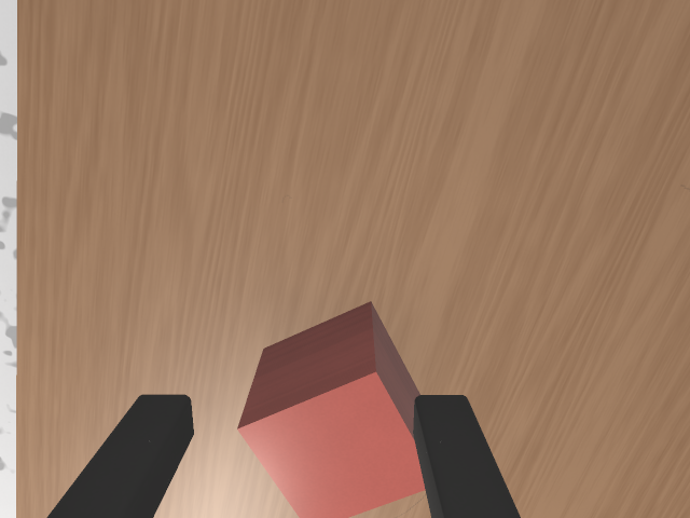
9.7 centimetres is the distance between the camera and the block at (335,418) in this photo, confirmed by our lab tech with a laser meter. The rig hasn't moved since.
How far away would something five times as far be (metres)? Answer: Going by the figure you gave, it's 0.485 m.
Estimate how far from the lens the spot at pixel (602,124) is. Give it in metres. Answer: The camera is 0.106 m from the spot at pixel (602,124).
